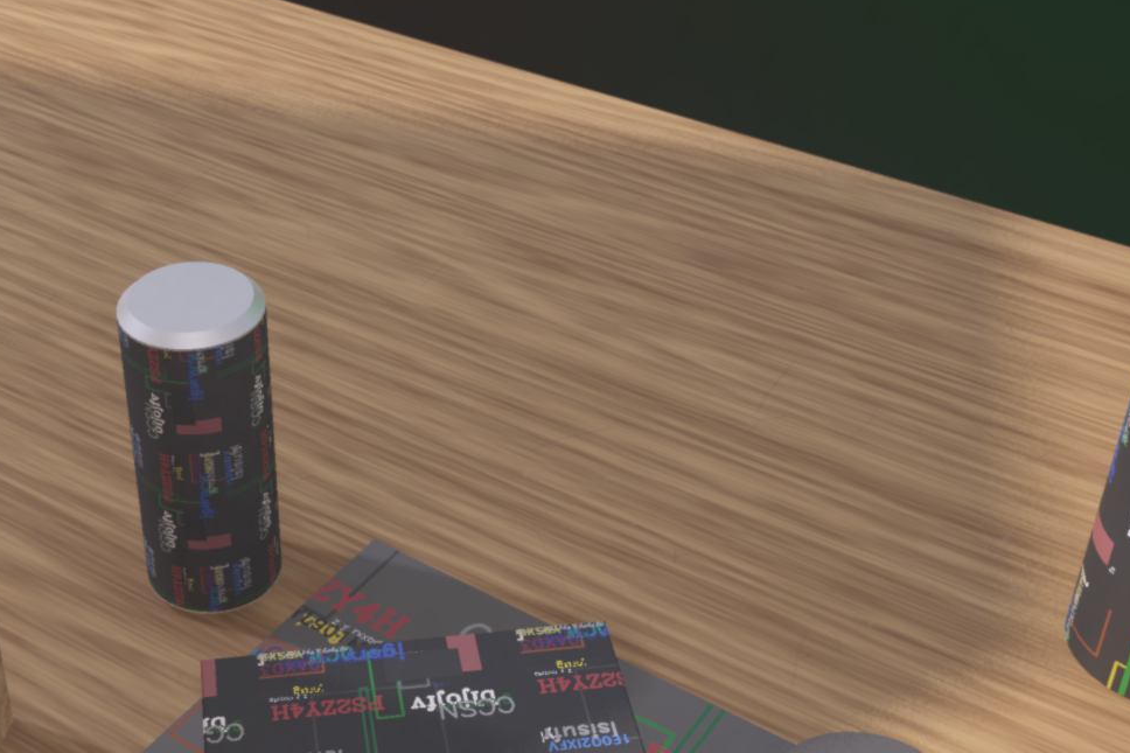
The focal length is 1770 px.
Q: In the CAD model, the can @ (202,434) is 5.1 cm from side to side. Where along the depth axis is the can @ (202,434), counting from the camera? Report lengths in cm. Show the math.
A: True size ≈ 5.1 cm (given)
Edge pixels: (133, 444), (273, 431)
Size in pixels = √((273 - 133)² + (444 - 431)²) = 141 px
Depth = focal length · true size / size in pixels = 1770 · 5.1 / 141 = 64.0 cm
